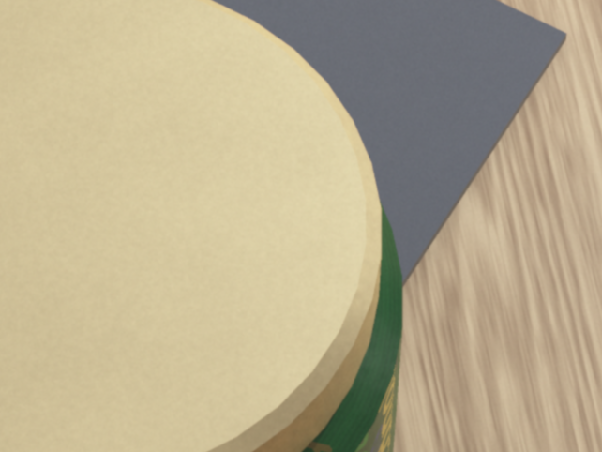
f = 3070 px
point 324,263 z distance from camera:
38.8 centimeters
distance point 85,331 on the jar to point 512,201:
16.6 centimeters
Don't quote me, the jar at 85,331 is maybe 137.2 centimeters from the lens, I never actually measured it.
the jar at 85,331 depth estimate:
38.2 centimeters
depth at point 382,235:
41.1 centimeters
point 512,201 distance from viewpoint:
53.4 centimeters
